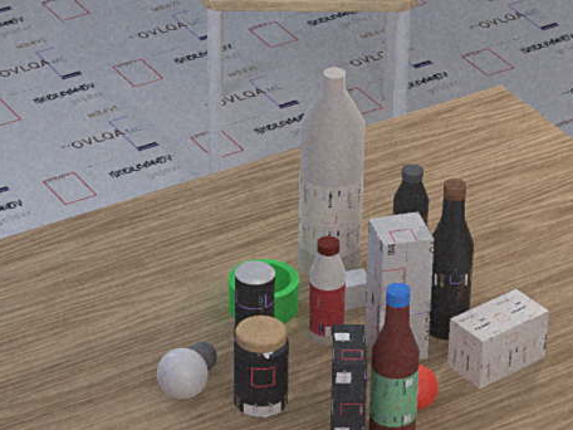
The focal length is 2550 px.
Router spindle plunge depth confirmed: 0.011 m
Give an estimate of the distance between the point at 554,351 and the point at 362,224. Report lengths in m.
0.4 m.
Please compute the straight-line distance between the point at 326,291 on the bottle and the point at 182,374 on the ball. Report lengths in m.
0.24 m.
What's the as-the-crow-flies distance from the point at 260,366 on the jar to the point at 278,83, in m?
2.51 m.
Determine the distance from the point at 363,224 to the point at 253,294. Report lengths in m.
0.4 m.
